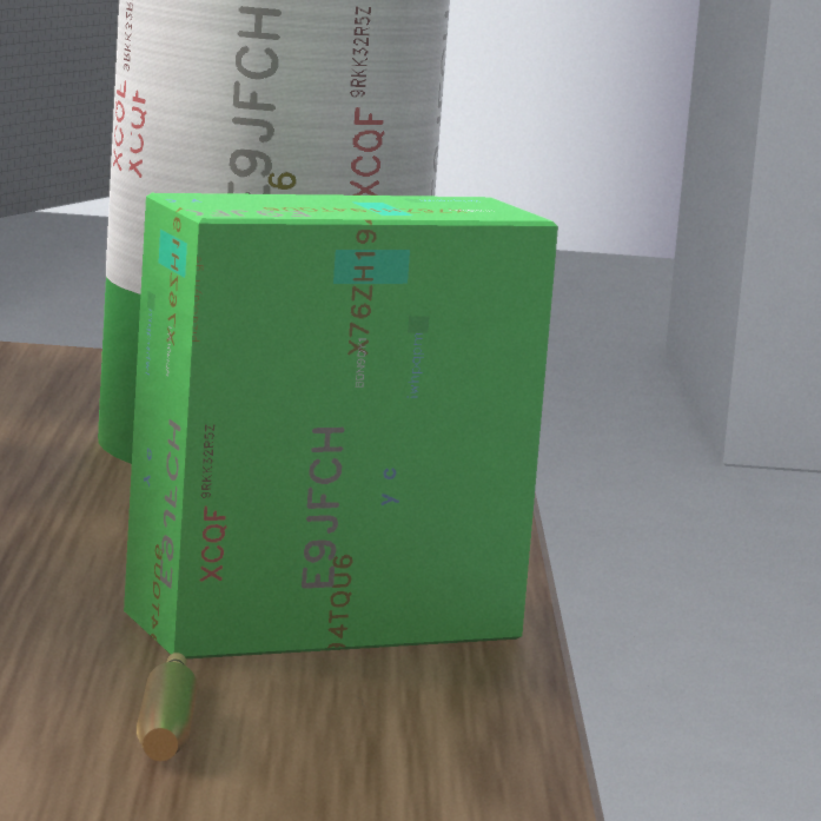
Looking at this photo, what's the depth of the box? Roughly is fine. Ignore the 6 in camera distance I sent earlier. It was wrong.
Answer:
21 in
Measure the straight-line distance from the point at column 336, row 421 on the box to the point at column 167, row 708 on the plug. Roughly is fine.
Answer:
3 in
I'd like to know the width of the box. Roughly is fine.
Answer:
3 in
